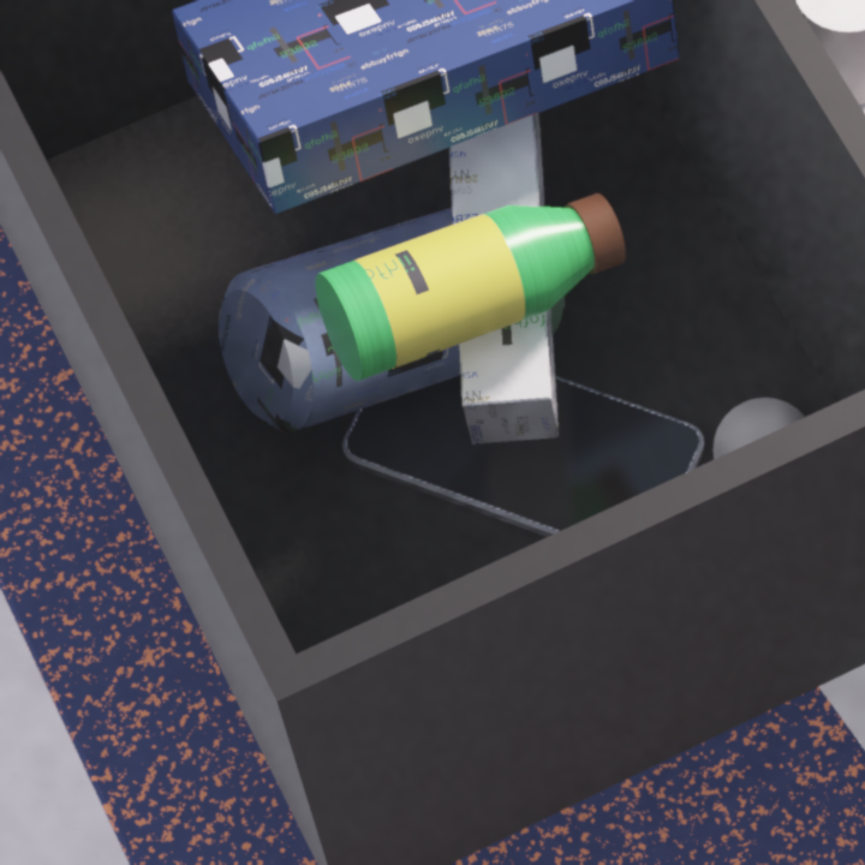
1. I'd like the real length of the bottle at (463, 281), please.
I'd put the bottle at (463, 281) at 0.12 m.
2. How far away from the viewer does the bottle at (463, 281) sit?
Estimated at 1.5 m.
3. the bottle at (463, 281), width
About 0.04 m across.
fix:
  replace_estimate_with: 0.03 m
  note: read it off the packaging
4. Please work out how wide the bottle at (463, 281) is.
No need to estimate: it's 0.03 m.
